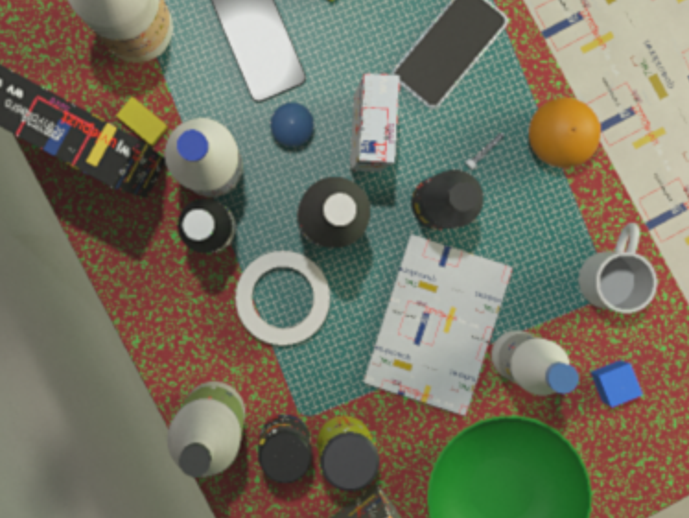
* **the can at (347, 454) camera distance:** 49.8 inches
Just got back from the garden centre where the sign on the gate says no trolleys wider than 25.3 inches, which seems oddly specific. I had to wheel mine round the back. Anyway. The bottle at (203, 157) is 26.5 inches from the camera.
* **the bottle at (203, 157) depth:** 26.5 inches
